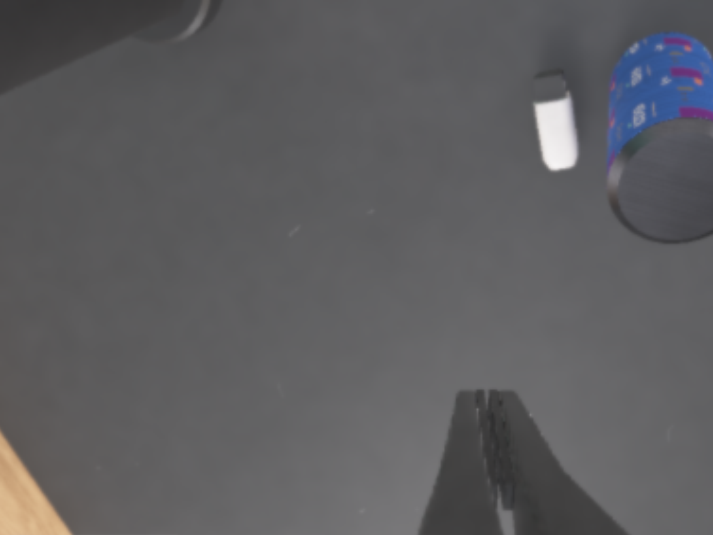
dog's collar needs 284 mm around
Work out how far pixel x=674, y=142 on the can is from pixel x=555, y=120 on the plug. Somewhere around 132 mm.
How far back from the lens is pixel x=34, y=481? Approximately 836 mm.
